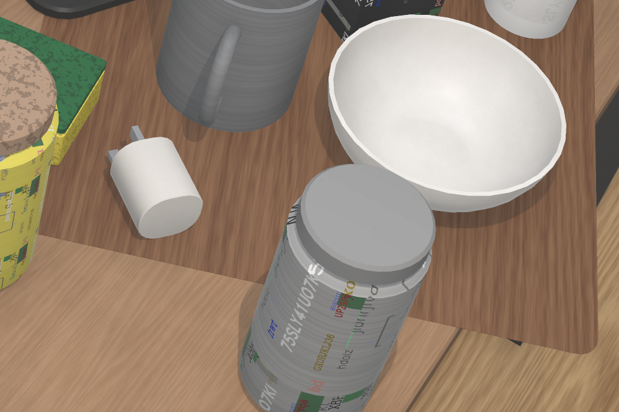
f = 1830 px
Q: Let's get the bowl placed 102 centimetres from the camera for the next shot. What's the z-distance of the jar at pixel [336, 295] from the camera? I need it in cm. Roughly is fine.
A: Approx. 92 centimetres.
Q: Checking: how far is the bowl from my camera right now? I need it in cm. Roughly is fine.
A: Approx. 119 centimetres.
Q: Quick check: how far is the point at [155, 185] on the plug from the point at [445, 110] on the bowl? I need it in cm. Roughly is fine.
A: Approx. 23 centimetres.
